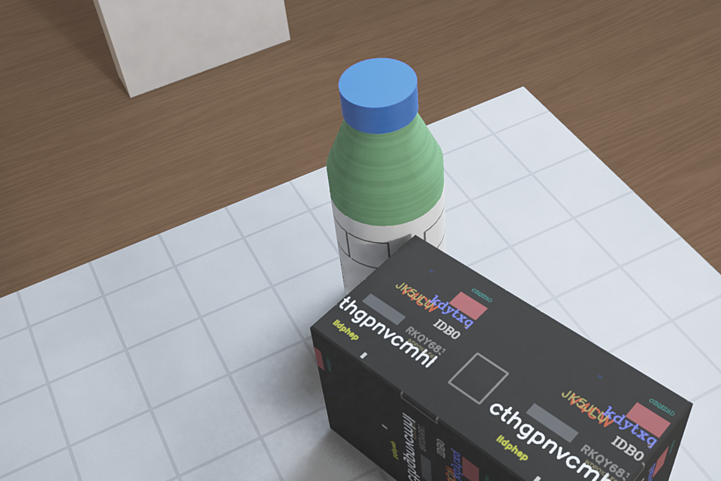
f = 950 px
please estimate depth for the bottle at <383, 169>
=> around 37 cm
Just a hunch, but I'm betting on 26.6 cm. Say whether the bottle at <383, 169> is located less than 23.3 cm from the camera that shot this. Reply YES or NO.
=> NO
